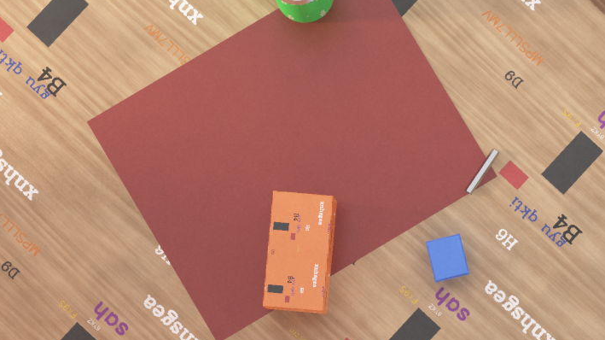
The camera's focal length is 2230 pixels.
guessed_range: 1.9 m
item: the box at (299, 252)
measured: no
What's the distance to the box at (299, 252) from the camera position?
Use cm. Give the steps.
Physical span ≈ 6.8 cm
Opposite edges: (268, 249), (331, 255)
Span in pixels = sqrt((331 - 268)^2 + (255 - 249)^2) = 63 px
Depth = focal length * physical span / span in pixels = 2230 * 6.8 / 63 = 240.7 cm
